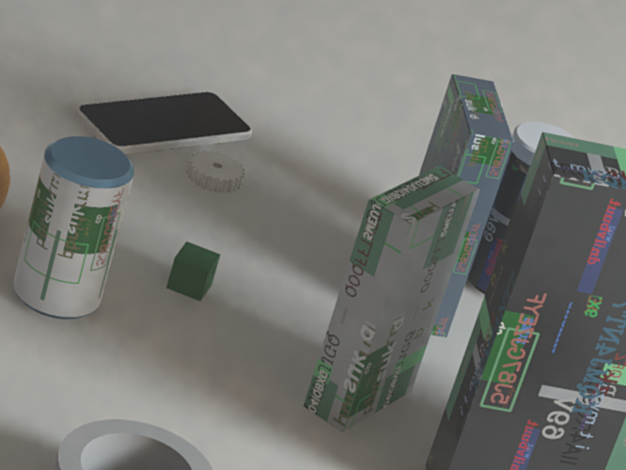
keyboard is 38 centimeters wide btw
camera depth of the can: 190 centimeters
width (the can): 6 centimeters
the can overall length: 13 centimeters
